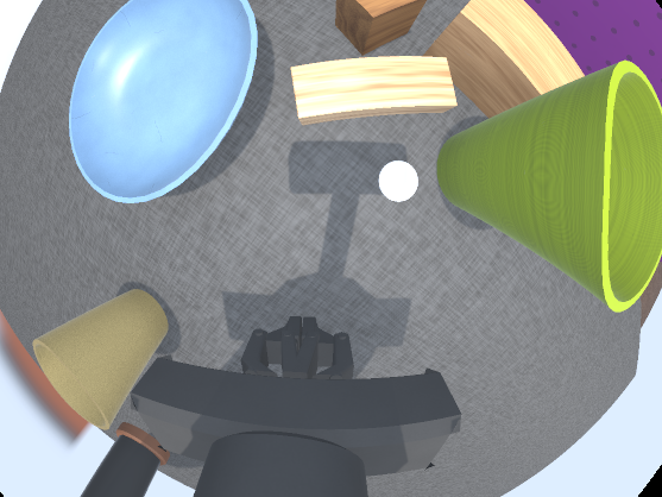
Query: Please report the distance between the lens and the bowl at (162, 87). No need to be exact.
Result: 11 cm.
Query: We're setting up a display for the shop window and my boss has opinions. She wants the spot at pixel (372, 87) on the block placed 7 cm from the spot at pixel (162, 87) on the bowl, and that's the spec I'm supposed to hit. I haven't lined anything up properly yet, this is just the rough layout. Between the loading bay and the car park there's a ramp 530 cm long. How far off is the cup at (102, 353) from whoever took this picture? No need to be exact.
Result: 9 cm.
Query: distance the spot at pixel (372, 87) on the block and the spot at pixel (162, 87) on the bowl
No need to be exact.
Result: 13 cm.
